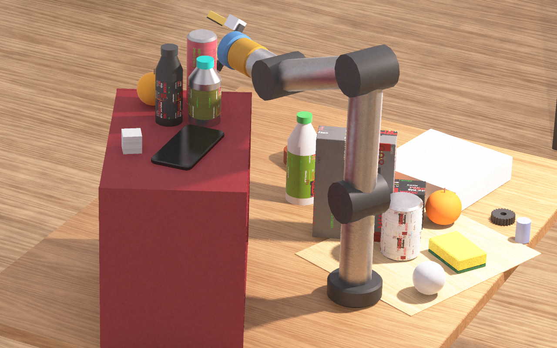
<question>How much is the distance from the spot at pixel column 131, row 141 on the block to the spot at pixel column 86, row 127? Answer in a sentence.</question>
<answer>The direct distance between the spot at pixel column 131, row 141 on the block and the spot at pixel column 86, row 127 works out to 2.39 meters.</answer>
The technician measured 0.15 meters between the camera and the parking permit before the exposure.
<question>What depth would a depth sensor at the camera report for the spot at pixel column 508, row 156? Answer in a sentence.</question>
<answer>The distance from the camera to the spot at pixel column 508, row 156 is 4.32 meters.</answer>
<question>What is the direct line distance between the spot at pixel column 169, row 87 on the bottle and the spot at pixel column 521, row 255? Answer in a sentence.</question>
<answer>The distance from the spot at pixel column 169, row 87 on the bottle to the spot at pixel column 521, row 255 is 0.76 meters.</answer>
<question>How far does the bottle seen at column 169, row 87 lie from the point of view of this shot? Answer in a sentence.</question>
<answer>The camera depth at the bottle seen at column 169, row 87 is 3.77 meters.</answer>
